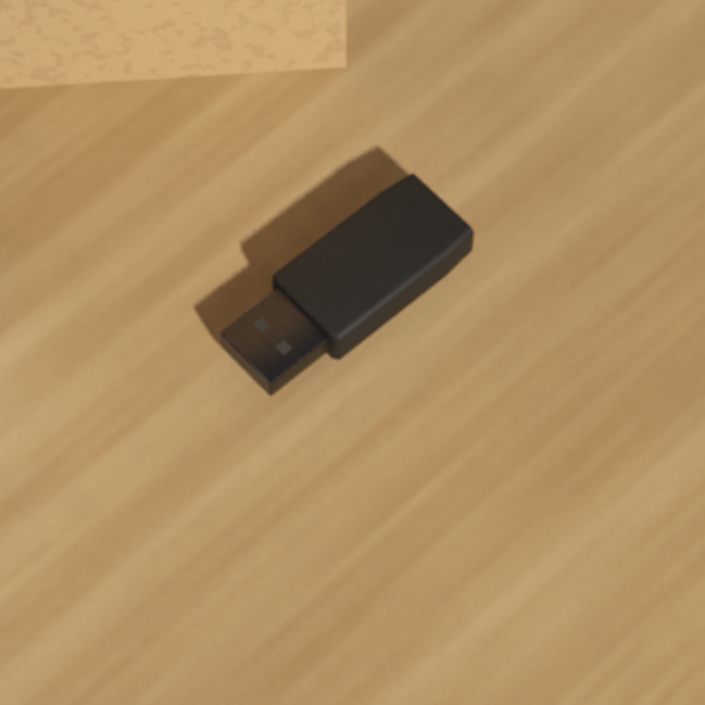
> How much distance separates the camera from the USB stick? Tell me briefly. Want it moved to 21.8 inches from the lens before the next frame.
Around 14.3 inches.
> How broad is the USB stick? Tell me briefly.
0.7 inches
